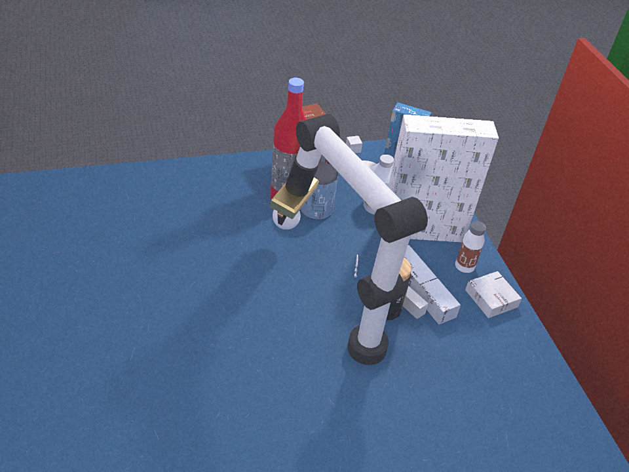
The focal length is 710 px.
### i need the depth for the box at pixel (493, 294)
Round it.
Close to 142 centimeters.

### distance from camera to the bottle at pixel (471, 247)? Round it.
Around 145 centimeters.

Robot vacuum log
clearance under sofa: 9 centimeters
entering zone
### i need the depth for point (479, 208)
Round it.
The camera is 302 centimeters from point (479, 208).

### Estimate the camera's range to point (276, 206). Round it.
Approximately 137 centimeters.

